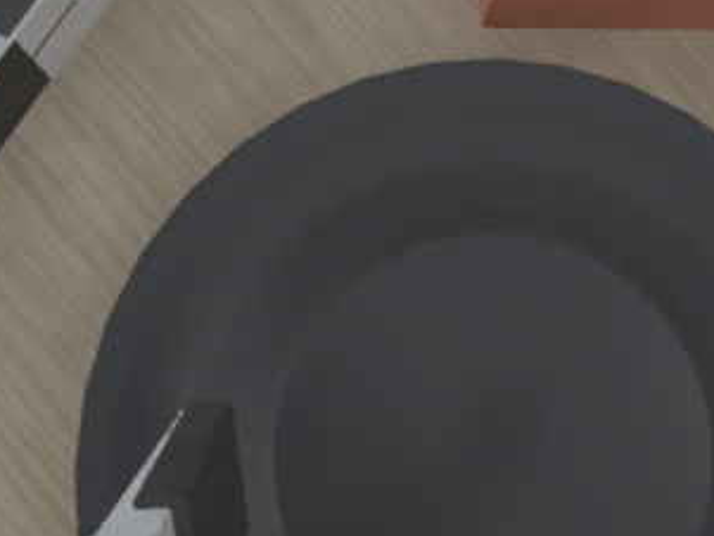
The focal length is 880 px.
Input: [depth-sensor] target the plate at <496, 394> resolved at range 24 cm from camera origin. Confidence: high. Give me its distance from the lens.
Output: 24 cm.
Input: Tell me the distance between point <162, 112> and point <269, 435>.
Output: 9.4 cm.
